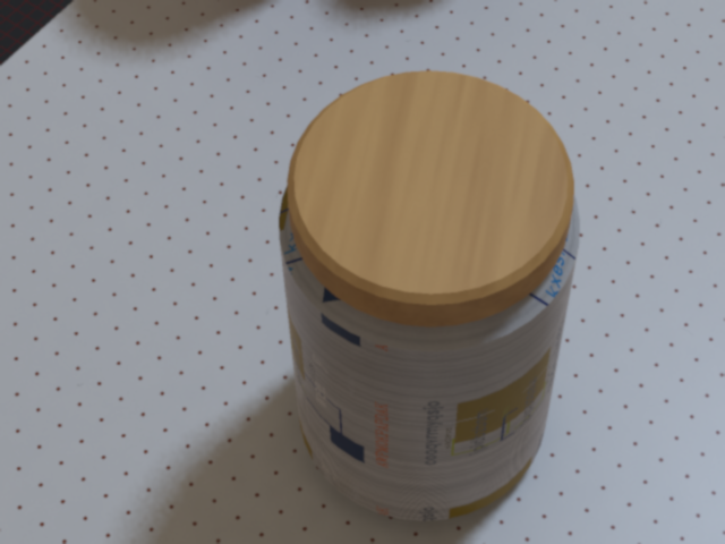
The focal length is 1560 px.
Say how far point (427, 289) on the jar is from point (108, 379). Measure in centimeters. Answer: 17.9 centimetres
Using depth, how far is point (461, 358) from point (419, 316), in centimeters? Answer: 2.1 centimetres
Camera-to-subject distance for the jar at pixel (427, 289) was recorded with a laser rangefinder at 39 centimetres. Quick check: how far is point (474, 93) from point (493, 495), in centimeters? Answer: 13.9 centimetres
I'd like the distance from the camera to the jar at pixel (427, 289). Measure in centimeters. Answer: 39 centimetres
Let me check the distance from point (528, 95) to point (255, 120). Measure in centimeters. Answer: 10.4 centimetres
